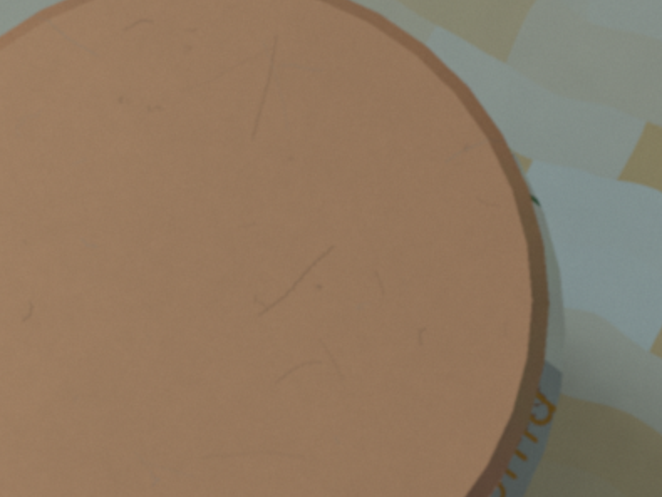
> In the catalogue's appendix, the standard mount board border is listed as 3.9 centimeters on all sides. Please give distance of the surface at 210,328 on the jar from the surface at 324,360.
Approx. 1.2 centimeters.
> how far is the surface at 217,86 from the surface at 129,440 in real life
Approx. 3.9 centimeters.
